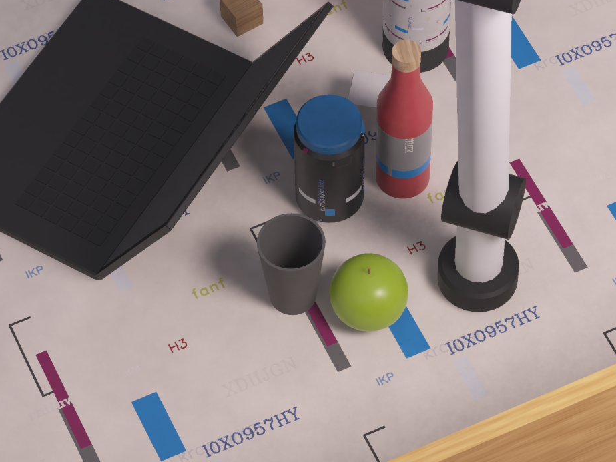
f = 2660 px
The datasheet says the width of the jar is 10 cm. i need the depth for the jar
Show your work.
Real size ≈ 10.0 cm (your figure)
Endpoints: (294, 158), (364, 158)
Size in pixels = 364 - 294 = 70 px
Distance = focal length * real size / size in pixels = 2660 * 10.0 / 70 = 380.0 cm
